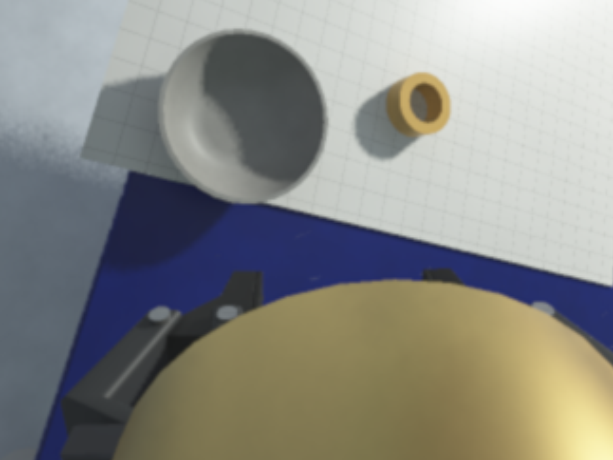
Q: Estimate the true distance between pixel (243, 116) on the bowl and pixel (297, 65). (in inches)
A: About 2 in.
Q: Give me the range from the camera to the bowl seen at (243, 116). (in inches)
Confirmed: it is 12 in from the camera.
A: 12 in from the camera.
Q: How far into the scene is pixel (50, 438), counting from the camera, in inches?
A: The camera is 11 in from pixel (50, 438).
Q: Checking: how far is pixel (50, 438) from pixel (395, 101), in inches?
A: I get 11.7 in.
